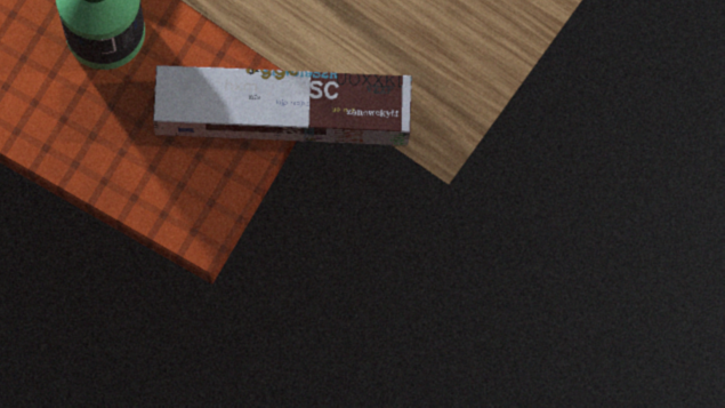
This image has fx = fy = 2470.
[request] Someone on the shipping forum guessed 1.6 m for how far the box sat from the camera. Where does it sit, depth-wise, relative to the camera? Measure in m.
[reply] 1.85 m
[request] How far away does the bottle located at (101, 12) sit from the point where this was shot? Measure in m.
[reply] 1.81 m
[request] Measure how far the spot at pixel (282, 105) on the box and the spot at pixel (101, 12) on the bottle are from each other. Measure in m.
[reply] 0.16 m
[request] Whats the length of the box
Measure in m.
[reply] 0.19 m
